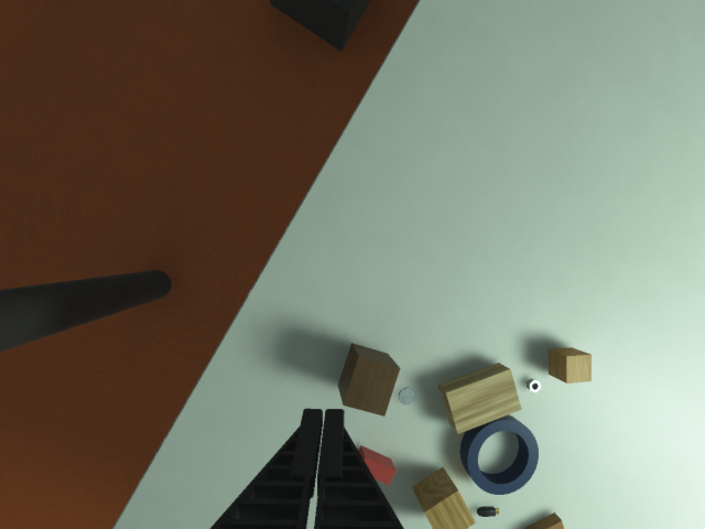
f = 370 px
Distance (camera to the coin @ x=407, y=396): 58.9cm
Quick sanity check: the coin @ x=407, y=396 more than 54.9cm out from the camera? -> Yes
